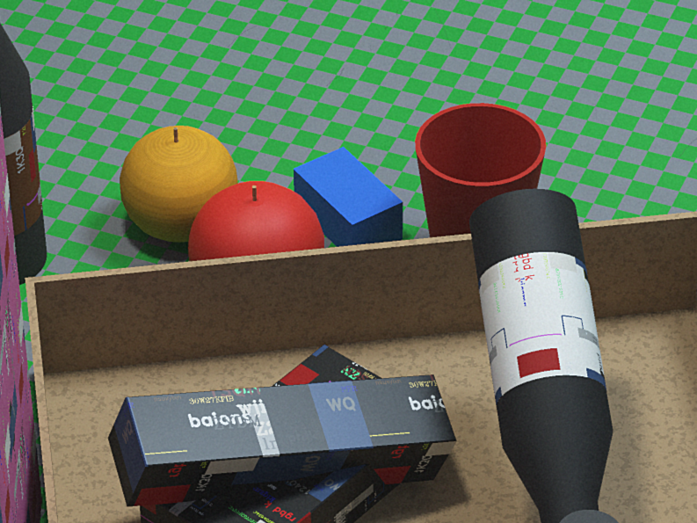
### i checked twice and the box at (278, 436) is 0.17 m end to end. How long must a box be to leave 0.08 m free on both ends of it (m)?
0.33 m

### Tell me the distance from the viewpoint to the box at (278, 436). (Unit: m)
about 1.52 m

